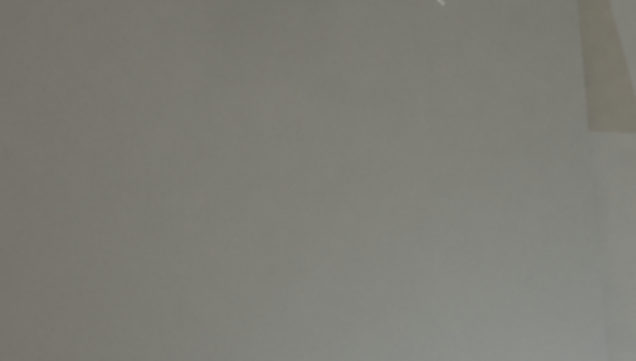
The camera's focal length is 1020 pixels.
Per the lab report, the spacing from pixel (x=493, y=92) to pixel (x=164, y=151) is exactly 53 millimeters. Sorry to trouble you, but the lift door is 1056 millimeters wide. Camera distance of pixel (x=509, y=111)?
Approx. 157 millimeters.
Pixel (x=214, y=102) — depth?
Approx. 141 millimeters.
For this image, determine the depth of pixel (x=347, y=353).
Approx. 131 millimeters.
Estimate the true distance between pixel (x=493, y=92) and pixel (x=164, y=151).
53 millimeters.
